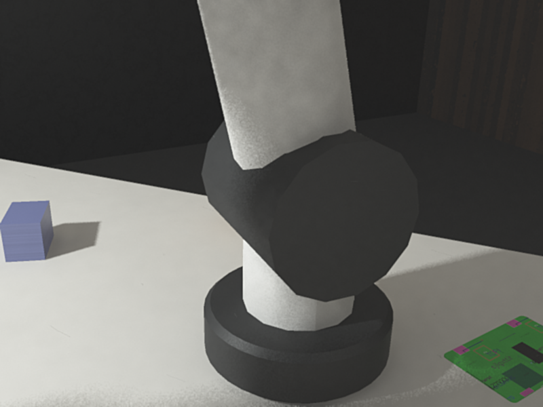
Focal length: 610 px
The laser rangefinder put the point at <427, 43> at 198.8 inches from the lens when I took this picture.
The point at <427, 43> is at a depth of 198.8 inches.
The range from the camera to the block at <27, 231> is 25.2 inches.
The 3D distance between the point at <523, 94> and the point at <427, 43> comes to 40.4 inches.
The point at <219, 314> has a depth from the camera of 19.1 inches.
